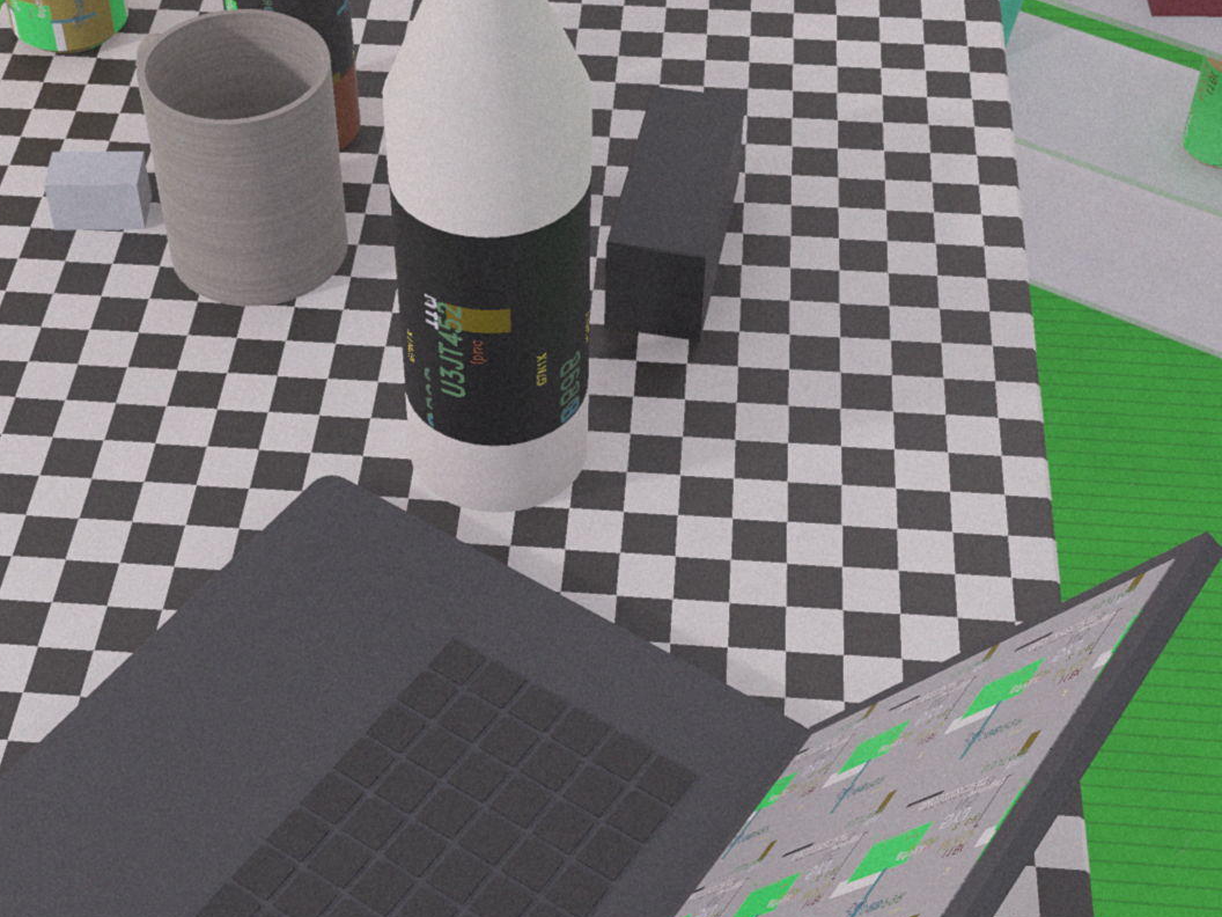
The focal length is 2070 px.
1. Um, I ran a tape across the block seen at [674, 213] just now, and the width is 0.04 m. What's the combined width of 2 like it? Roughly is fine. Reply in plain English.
That would be 0.08 m.
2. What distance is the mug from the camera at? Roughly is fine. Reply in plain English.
Seen from the camera, the mug lies at a depth of 0.71 m.
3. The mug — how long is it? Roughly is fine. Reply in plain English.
The overall length of the mug works out to 0.11 m.
